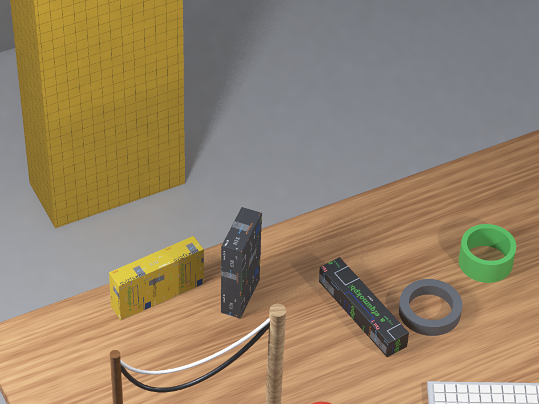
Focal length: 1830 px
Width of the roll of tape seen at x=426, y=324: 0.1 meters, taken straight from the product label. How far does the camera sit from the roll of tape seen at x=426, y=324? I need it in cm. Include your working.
Physical size = 10.0 cm, as given
Edge pixels: (399, 302), (460, 311)
Size in the image = √((460 - 399)² + (311 - 302)²) = 62 px
Depth = focal length · physical size / size in the image = 1830 · 10.0 / 62 = 295.2 cm
